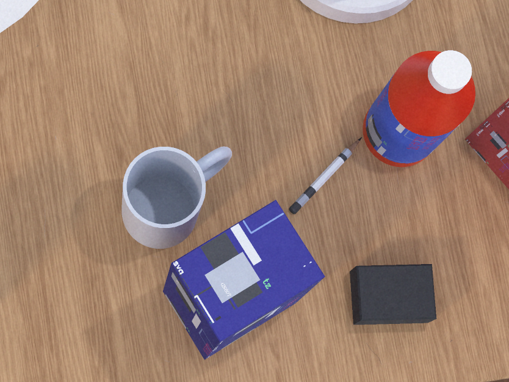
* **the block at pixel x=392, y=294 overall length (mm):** 67
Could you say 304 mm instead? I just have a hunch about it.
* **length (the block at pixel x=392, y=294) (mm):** 67
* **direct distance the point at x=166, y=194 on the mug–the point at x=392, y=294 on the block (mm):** 207
